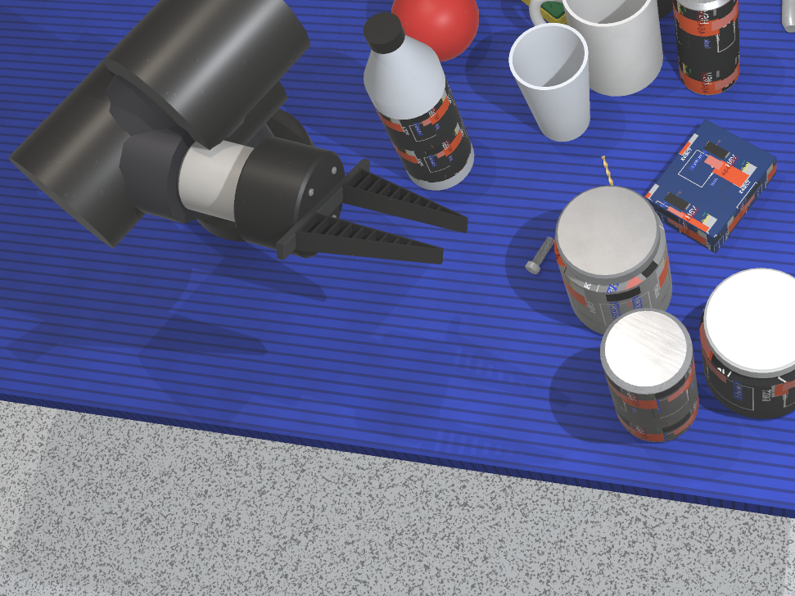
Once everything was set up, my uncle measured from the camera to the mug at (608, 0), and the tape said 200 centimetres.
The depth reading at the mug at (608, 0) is 200 centimetres.
